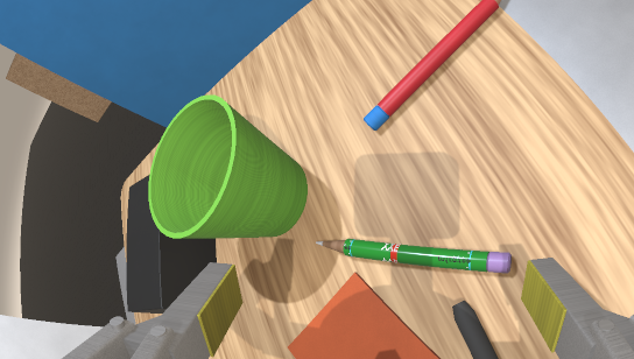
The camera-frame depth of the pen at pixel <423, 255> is 17.7 centimeters.
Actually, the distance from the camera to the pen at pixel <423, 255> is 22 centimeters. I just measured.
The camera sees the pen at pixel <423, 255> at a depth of 22 centimeters.
